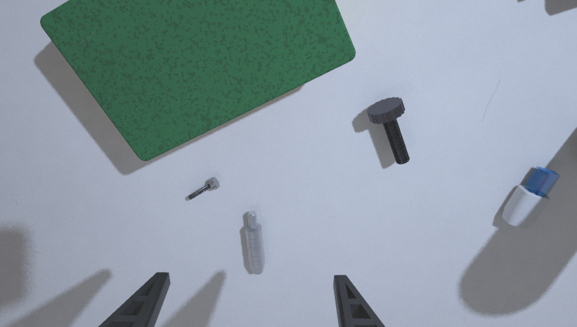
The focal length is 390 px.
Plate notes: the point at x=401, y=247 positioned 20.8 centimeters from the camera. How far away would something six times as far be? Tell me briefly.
Going by the figure you gave, it's 124.8 centimeters.
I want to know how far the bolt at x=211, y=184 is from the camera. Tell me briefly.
Along the camera's viewing axis, the bolt at x=211, y=184 is 18.2 centimeters out.
